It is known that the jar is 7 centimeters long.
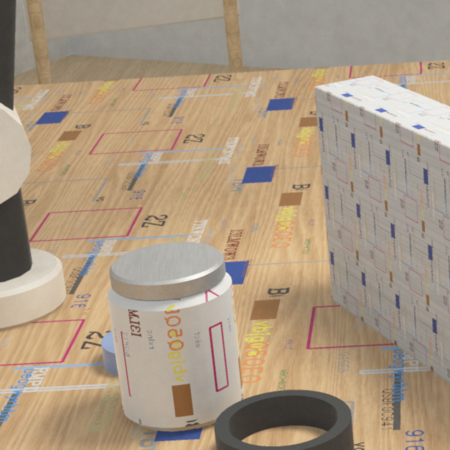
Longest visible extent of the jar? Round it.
7 centimeters.
